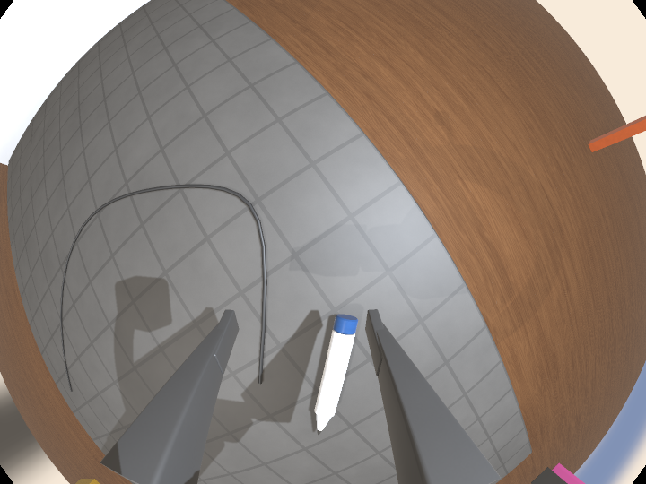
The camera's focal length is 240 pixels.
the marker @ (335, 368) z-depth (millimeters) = 179
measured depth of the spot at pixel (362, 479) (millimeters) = 189
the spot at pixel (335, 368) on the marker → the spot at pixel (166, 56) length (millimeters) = 415
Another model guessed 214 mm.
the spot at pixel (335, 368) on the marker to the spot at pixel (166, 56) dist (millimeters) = 415
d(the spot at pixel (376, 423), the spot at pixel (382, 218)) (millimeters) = 203
